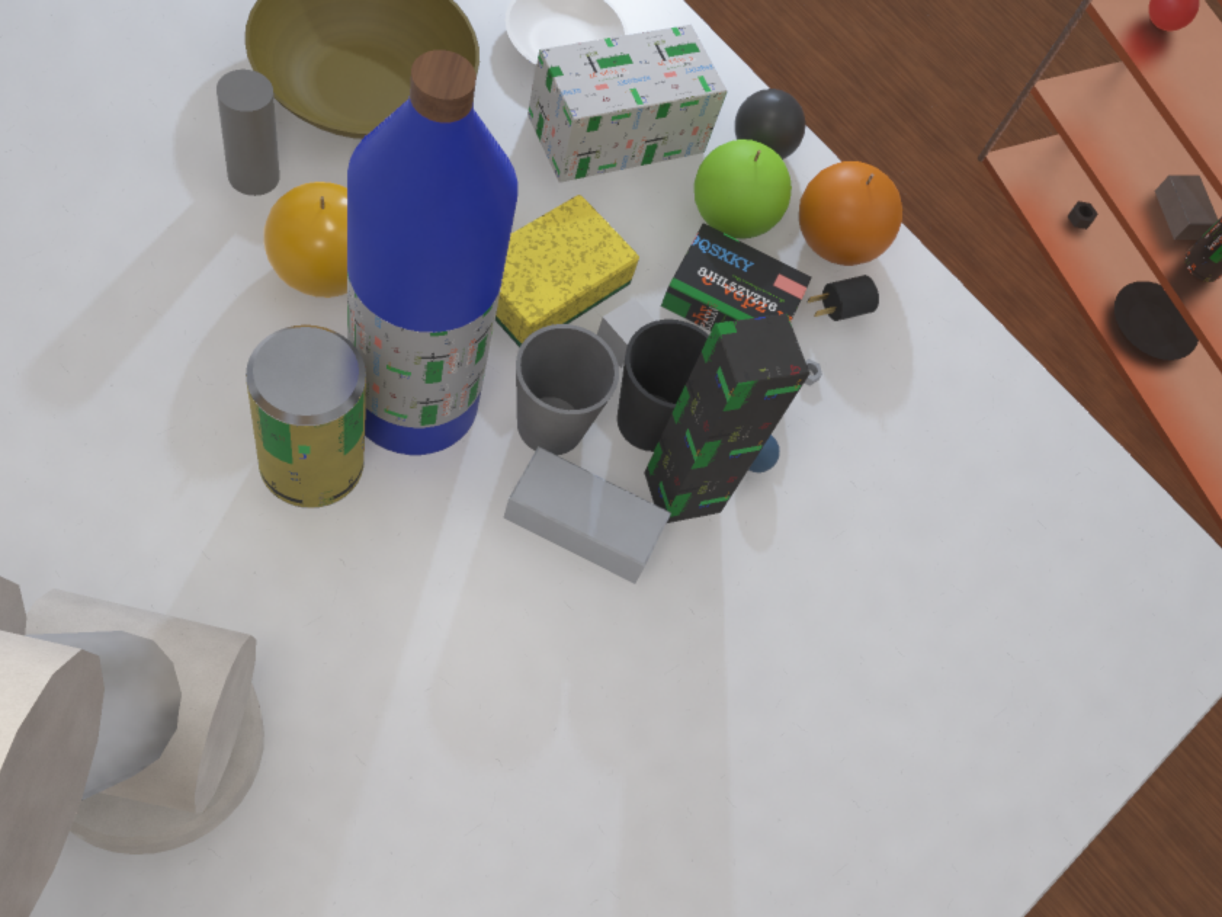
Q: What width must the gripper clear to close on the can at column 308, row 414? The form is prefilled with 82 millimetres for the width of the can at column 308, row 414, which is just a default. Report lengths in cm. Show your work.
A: Depth ≈ 71.7 cm
Edge pixels: (252, 417), (363, 417)
Apparent span = 363 − 252 = 111 px
Focal length ≈ 1250 px
Actual span = depth × apparent span ÷ focal length = 71.7 × 111 ÷ 1250 = 6.4 cm
